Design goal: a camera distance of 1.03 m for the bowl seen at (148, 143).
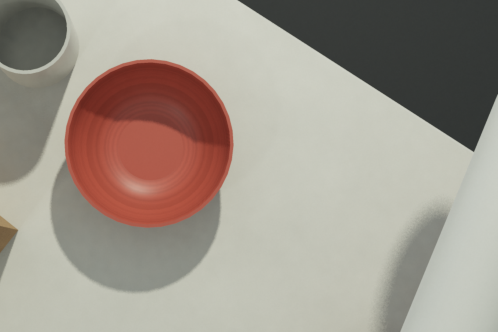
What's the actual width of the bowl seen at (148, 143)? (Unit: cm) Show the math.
Depth ~ 118.3 cm
Opposite edges: (73, 105), (224, 180)
Apparent span = sqrt((224 - 73)**2 + (180 - 105)**2) = 169 px
Focal length ~ 1330 px
Real span = depth * apparent span / focal length = 118.3 * 169 / 1330 = 15.0 cm
